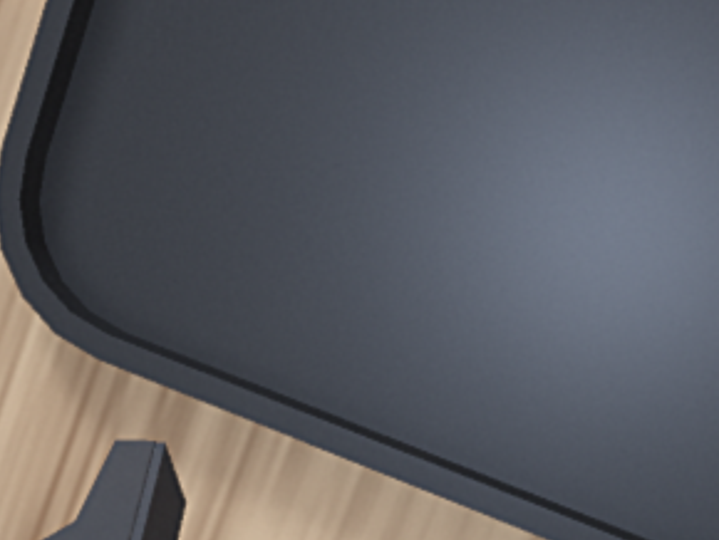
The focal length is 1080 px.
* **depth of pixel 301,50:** 21.8 centimetres
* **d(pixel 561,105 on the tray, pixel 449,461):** 7.2 centimetres
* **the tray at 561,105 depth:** 20.4 centimetres
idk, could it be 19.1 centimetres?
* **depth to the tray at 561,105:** 20.4 centimetres
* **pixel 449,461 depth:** 21 centimetres
